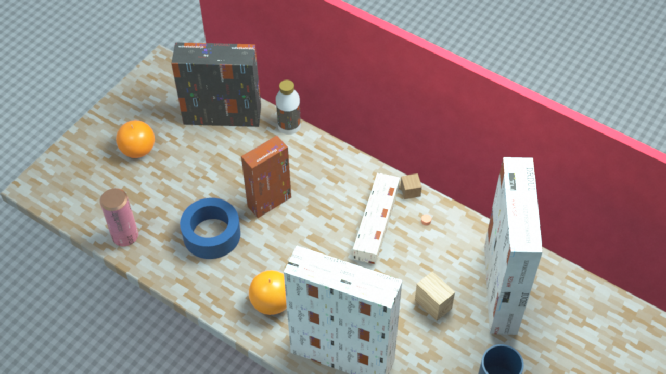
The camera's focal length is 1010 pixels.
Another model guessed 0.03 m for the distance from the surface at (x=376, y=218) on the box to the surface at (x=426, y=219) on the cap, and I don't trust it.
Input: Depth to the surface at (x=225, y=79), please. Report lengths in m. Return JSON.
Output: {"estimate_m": 2.08}
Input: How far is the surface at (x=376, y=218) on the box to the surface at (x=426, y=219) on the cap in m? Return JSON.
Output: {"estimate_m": 0.11}
